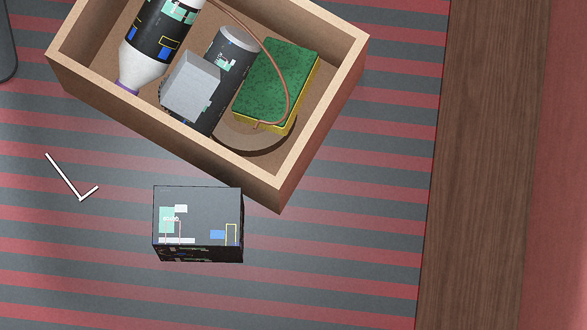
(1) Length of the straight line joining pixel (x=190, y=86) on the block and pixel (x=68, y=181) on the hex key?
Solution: around 0.25 m
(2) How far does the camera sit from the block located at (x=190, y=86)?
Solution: around 2.43 m
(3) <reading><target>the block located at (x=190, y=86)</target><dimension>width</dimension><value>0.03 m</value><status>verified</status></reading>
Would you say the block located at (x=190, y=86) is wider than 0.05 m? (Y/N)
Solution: N
